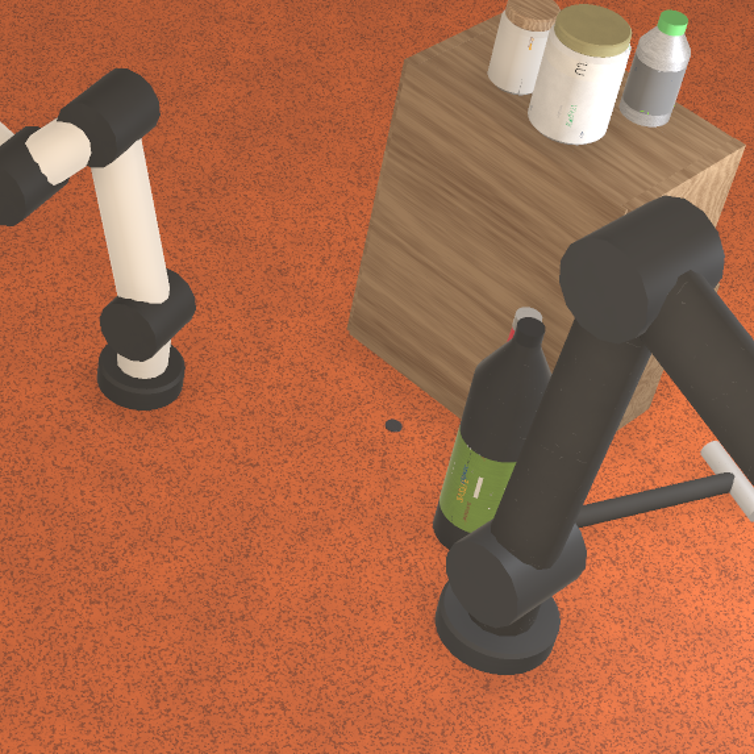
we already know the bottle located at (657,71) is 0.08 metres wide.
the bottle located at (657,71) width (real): 0.08 metres
